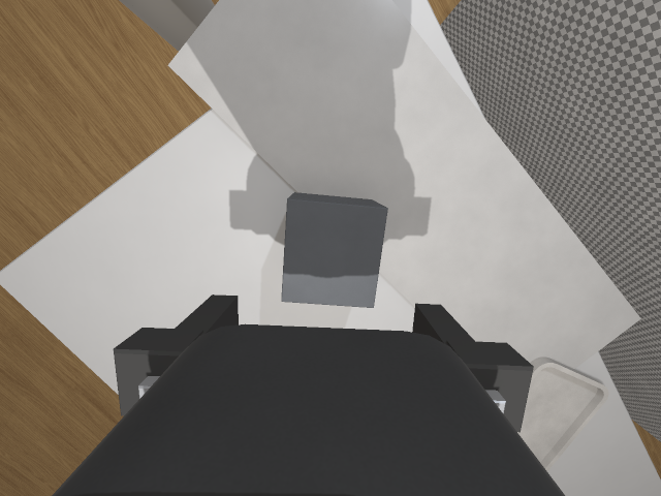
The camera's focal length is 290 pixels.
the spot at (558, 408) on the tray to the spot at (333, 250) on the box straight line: 42.5 cm
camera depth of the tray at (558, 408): 42 cm
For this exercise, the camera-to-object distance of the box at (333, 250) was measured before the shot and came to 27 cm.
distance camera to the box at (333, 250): 27 cm
